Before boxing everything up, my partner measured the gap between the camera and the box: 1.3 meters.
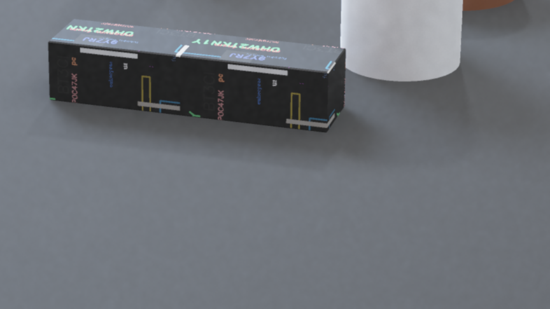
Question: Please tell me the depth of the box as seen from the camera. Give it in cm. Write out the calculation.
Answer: Depth ≈ 130.0 cm (as stated)
No estimate is needed, so the answer is 130.0 cm.
